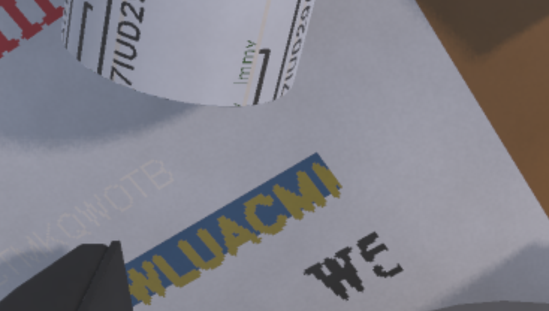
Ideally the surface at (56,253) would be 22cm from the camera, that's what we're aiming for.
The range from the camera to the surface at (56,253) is 16.6cm.
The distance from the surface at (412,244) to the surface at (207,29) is 6.8cm.
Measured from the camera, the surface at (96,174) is 15.8cm away.
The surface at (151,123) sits 15.3cm from the camera.
